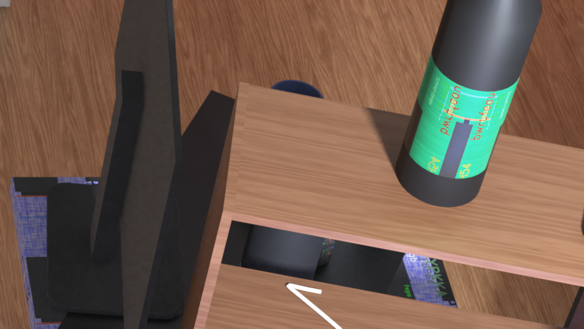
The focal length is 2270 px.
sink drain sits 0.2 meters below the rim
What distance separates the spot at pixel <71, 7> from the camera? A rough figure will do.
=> It's about 4.5 meters away.
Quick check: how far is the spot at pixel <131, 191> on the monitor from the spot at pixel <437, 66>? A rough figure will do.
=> ~0.7 meters
